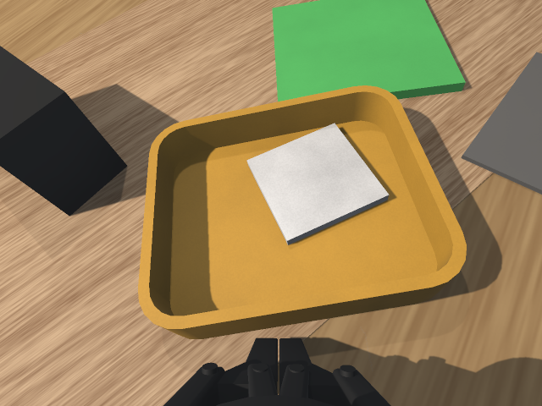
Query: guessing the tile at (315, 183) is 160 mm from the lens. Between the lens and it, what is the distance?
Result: 168 mm
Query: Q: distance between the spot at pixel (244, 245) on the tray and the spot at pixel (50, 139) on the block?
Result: 106 mm
